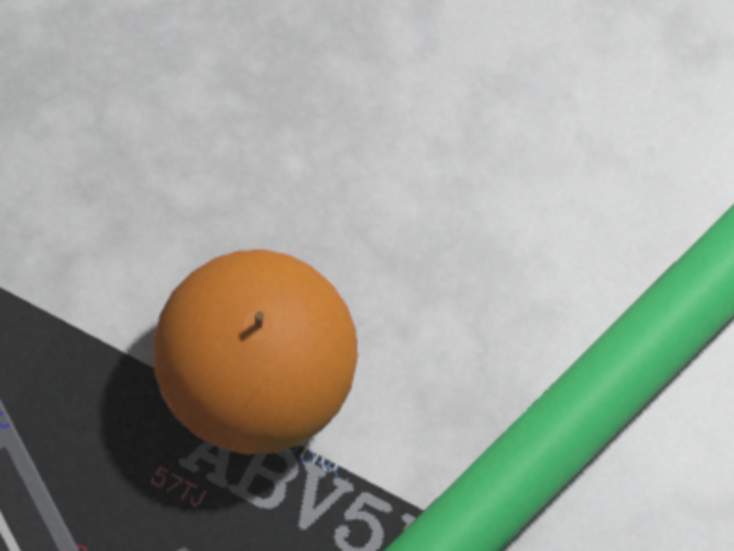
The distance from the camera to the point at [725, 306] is 0.948 meters.
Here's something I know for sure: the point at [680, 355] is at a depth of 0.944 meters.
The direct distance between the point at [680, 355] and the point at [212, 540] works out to 0.155 meters.
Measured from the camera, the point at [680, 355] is 0.944 meters away.
